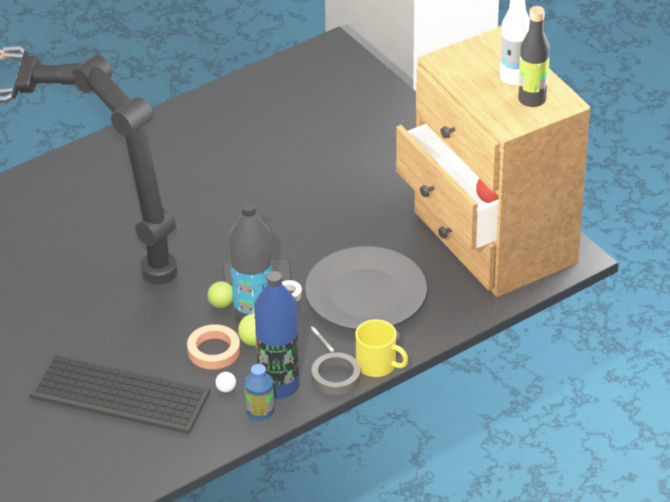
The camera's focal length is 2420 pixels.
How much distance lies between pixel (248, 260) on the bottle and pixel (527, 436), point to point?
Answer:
about 4 ft
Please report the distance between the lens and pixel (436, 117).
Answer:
about 17.2 ft
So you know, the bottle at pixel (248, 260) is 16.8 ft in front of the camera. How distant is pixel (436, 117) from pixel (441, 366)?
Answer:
about 3.8 ft
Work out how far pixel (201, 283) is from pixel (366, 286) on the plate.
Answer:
about 1.2 ft
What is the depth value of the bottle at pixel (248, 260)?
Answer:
16.8 ft
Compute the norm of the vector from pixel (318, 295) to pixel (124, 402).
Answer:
about 1.7 ft
